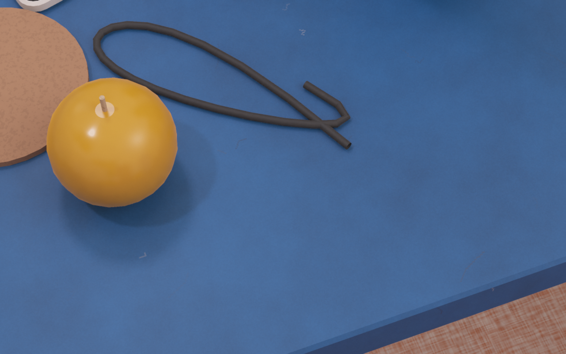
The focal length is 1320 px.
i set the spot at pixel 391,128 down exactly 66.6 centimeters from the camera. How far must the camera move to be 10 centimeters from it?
56.6 centimeters
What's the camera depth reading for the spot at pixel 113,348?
About 60.7 centimeters
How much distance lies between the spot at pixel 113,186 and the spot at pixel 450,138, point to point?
About 17.3 centimeters
